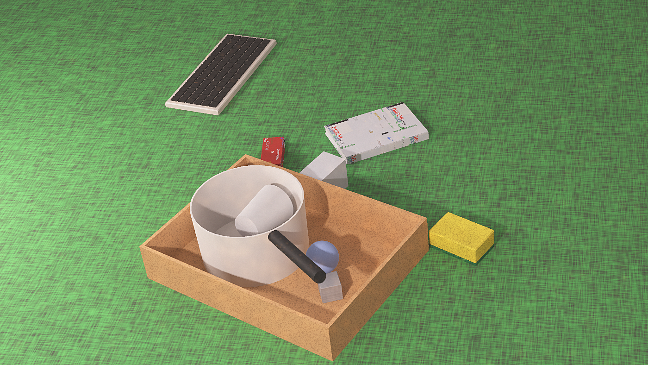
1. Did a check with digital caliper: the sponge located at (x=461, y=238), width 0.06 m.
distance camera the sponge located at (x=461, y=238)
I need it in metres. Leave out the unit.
1.59
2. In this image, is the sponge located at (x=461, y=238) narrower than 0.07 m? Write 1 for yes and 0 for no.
1
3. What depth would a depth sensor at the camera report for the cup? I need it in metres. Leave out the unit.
1.61
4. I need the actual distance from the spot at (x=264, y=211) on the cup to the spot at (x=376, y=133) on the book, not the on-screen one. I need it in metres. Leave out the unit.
0.32
